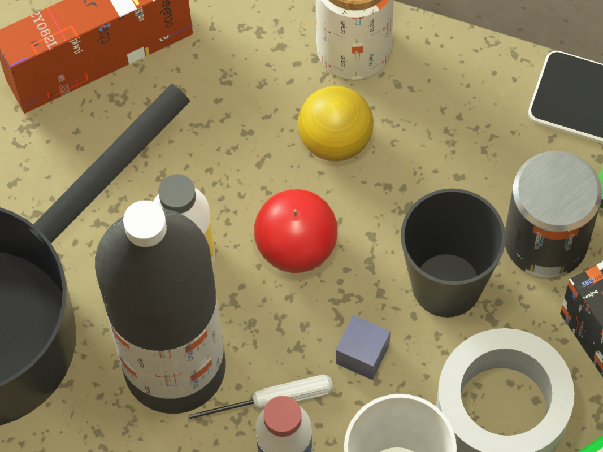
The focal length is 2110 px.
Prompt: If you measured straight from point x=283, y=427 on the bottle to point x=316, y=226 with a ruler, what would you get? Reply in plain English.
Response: That's roughly 0.2 meters.

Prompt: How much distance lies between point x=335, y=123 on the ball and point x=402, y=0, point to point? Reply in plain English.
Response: 0.7 meters or so.

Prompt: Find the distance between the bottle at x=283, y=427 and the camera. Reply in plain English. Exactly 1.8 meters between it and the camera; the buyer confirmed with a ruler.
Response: That's given as 1.8 meters.

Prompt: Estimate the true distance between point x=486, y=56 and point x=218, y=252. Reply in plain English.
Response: It comes to 0.3 meters.

